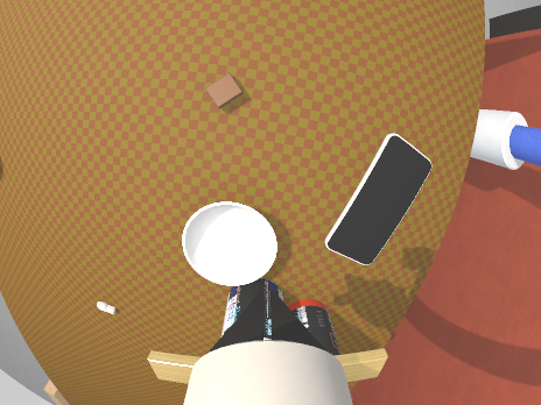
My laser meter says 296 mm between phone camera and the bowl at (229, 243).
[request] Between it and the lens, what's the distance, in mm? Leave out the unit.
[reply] 296
